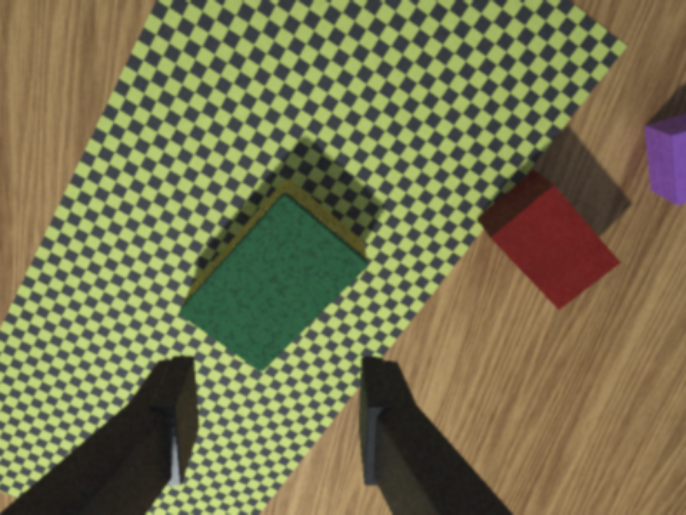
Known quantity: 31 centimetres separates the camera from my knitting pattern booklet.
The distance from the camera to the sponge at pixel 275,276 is 35 centimetres.
